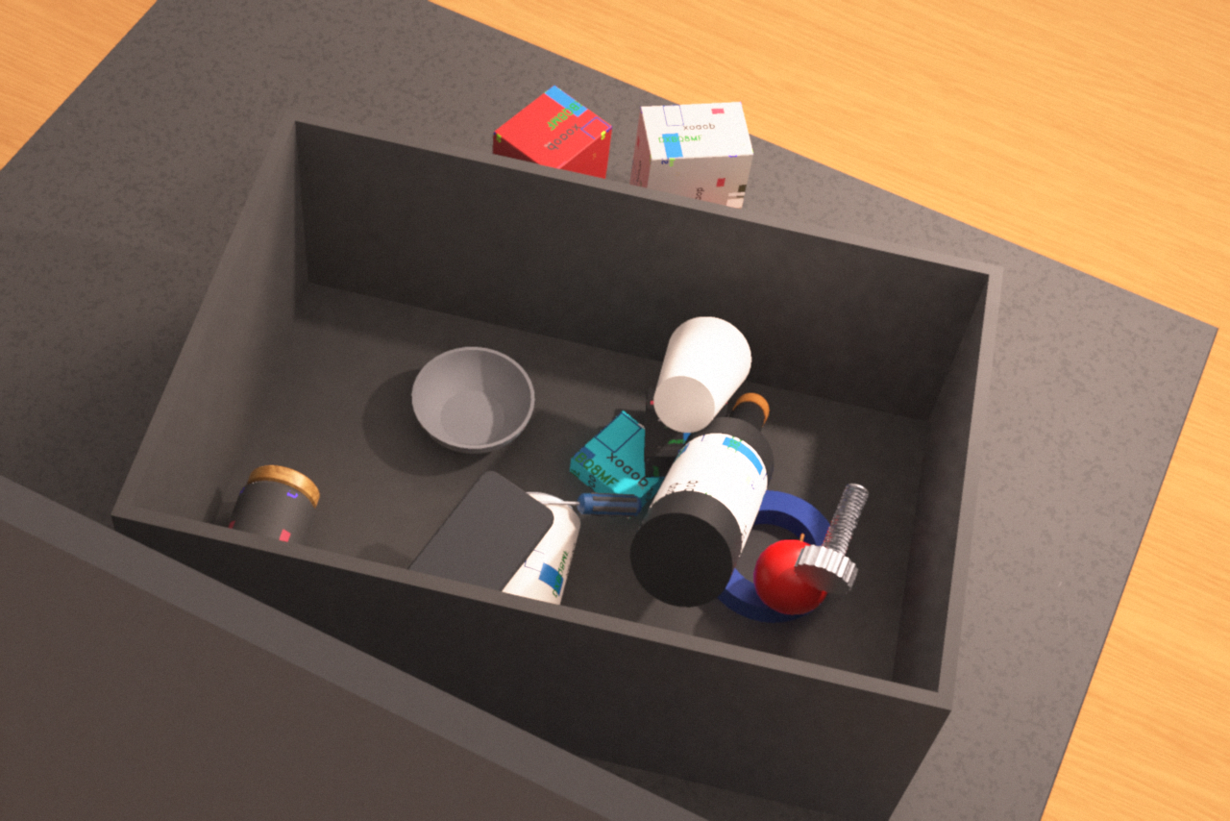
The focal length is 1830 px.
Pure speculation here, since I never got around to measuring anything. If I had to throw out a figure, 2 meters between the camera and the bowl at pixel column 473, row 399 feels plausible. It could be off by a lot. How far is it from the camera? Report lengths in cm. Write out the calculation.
Physical size ~ 10.5 cm
Edges: (412, 400), (533, 400)
Apparent size = 533 - 412 = 121 px
Depth = focal length * physical size / apparent size = 1830 * 10.5 / 121 = 158.8 cm
